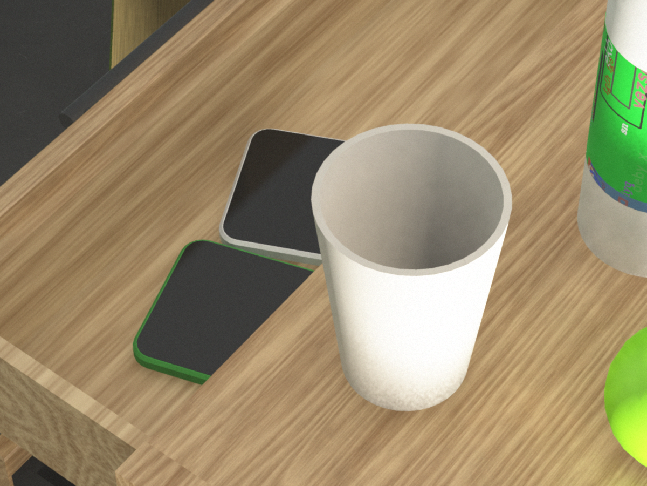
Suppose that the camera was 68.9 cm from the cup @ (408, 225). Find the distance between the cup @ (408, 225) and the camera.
68.9 cm.
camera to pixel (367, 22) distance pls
Around 93.8 cm.
